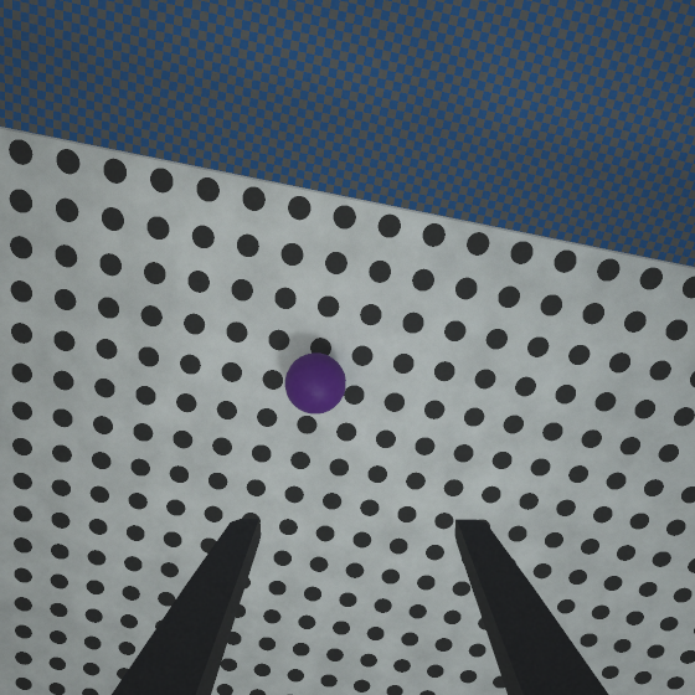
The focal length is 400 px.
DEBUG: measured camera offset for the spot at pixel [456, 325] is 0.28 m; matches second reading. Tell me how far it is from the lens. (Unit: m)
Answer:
0.28 m
